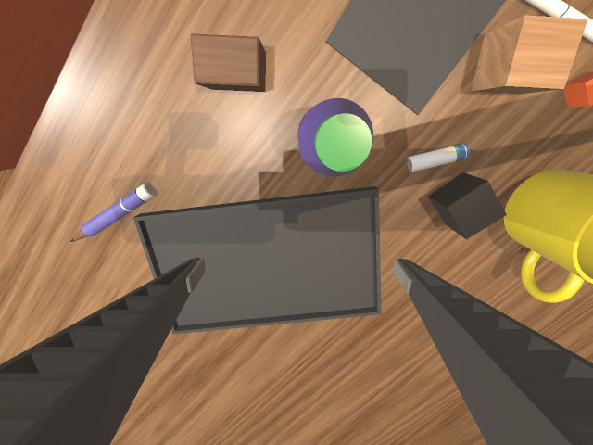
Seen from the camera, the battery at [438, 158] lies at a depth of 25 centimeters.
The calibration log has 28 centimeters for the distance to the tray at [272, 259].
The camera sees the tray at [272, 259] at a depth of 28 centimeters.
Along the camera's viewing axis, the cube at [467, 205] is 23 centimeters out.
